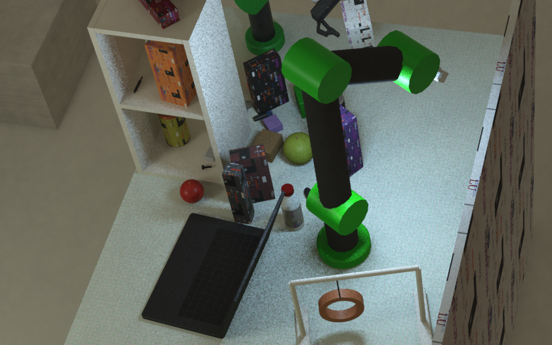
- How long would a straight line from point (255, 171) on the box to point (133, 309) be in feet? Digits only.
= 1.5
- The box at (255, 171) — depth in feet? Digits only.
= 11.3
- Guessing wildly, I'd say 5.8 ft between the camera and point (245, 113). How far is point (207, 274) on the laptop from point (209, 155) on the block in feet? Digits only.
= 1.2
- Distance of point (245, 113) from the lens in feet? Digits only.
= 11.9
